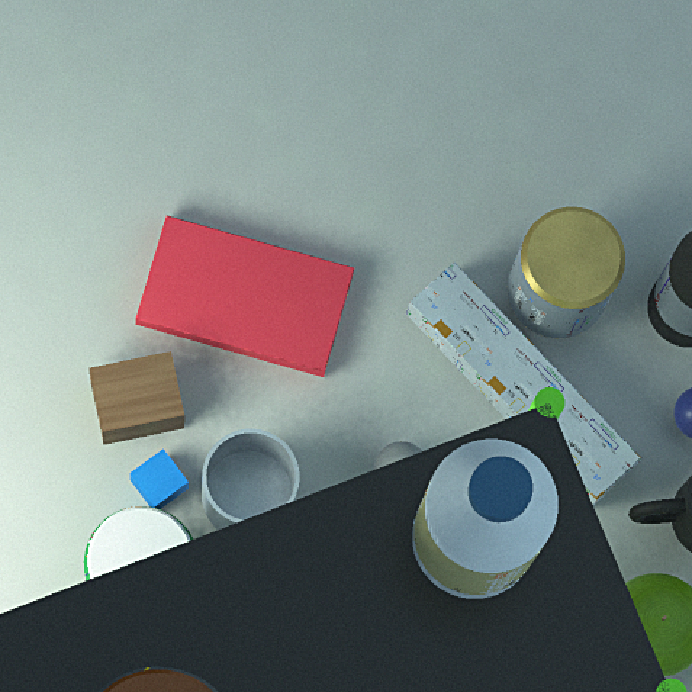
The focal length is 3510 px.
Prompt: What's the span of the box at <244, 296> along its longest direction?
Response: 0.14 m

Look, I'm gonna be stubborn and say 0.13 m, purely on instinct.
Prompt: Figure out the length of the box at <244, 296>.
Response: 0.14 m

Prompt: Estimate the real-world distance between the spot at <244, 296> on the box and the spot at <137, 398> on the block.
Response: 0.12 m

